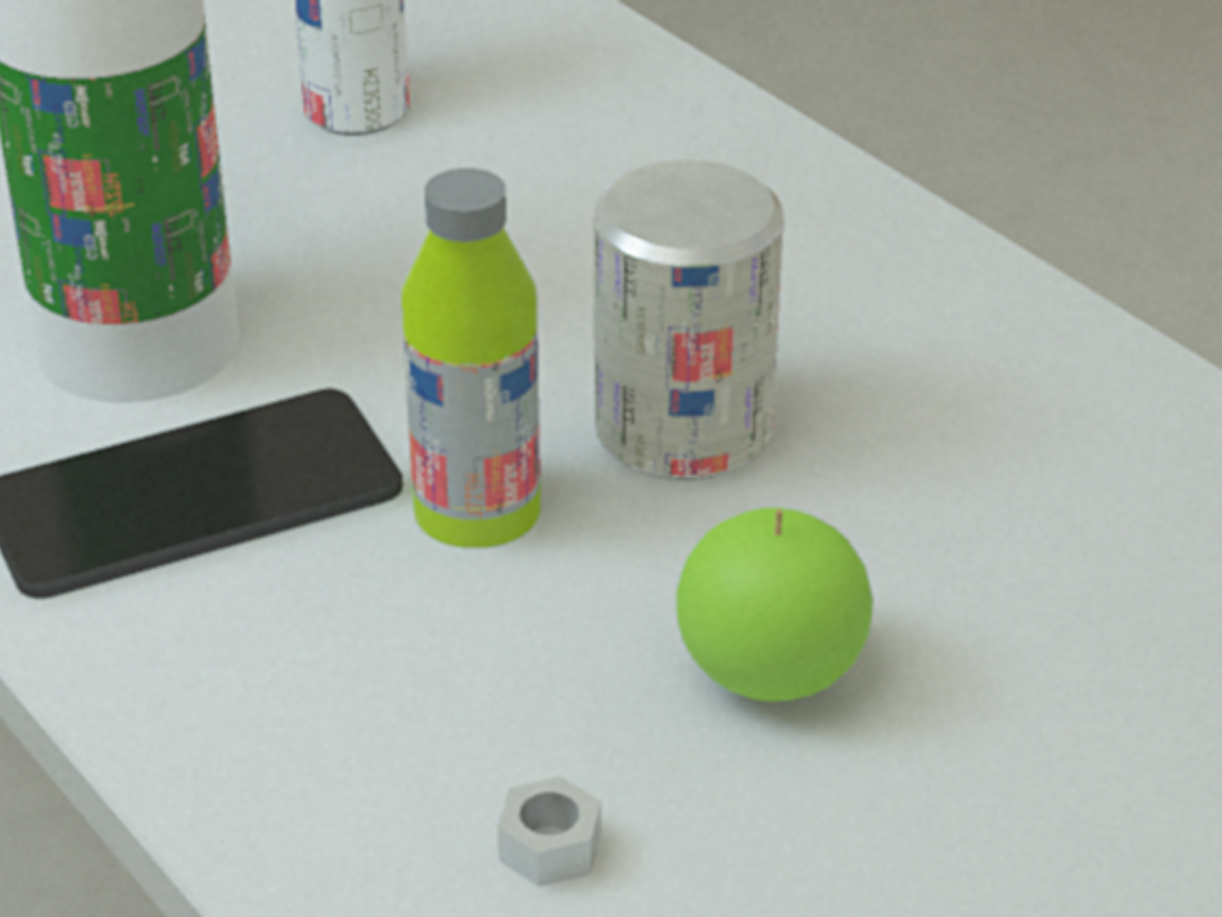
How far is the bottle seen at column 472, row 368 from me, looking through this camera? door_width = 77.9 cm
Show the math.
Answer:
Real span ≈ 4.9 cm
Endpoints: (406, 362), (537, 355)
Apparent span = √((537 - 406)² + (362 - 355)²) = 131 px
Focal length ≈ 2570 px
Depth = focal length × real span / apparent span = 2570 × 4.9 / 131 = 96.1 cm
